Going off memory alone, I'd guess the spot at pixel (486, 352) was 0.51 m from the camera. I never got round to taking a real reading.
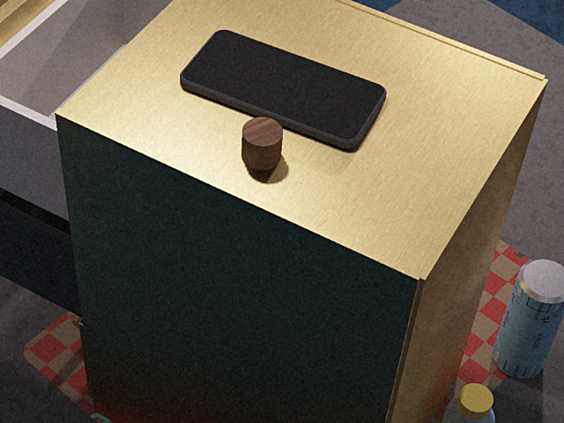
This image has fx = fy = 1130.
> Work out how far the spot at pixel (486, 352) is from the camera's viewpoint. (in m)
1.162
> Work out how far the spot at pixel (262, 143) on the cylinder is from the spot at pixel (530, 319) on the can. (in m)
0.427
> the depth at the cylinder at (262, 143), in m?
0.752
